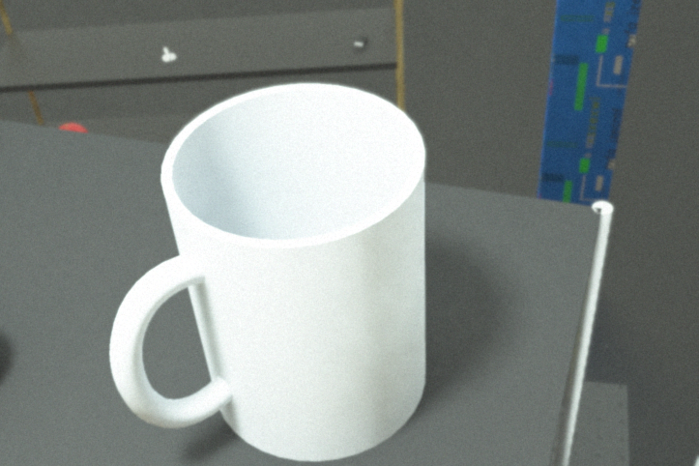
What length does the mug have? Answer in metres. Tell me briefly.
Roughly 0.134 m.
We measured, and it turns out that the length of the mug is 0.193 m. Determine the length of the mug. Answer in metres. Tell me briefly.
0.193 m.
